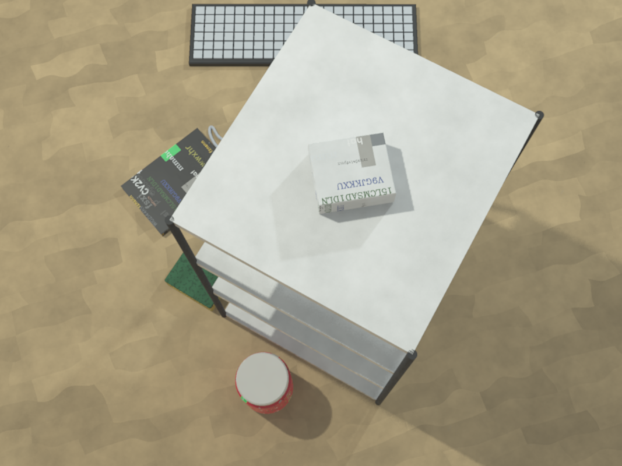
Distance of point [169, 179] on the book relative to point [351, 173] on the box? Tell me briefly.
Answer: About 0.65 metres apart.
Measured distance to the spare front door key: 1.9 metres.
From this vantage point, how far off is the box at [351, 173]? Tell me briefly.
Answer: Roughly 0.869 metres from the viewpoint.
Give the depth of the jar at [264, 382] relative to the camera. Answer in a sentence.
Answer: I'd estimate 1.226 metres.
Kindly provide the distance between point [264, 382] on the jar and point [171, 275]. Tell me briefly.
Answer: Straight line: 0.274 metres.
